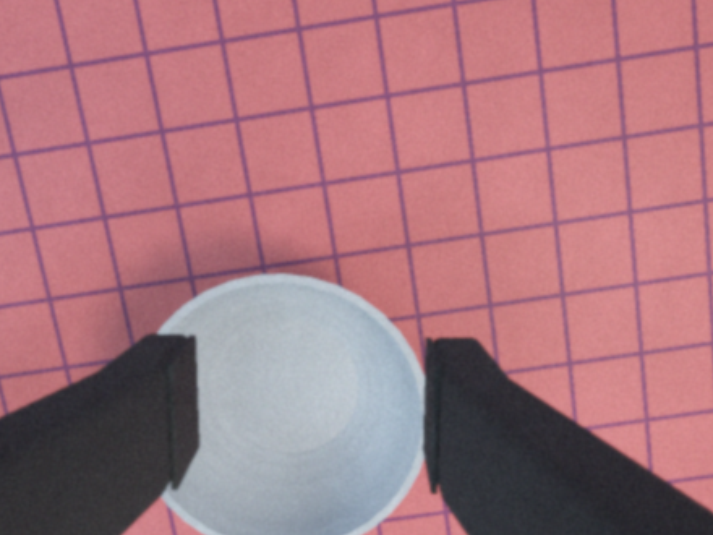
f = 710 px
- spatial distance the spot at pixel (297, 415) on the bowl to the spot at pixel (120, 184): 12 centimeters
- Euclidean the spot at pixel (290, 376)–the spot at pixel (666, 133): 18 centimeters
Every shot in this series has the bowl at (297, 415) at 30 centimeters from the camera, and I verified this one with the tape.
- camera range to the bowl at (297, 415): 30 centimeters
